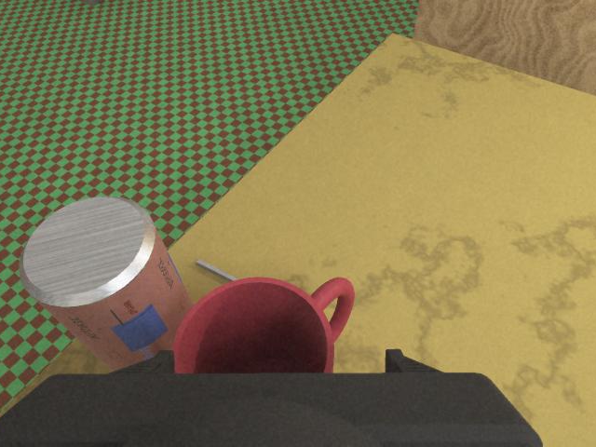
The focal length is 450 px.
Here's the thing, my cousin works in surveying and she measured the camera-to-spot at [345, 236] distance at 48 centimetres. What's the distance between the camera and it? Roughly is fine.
48 centimetres
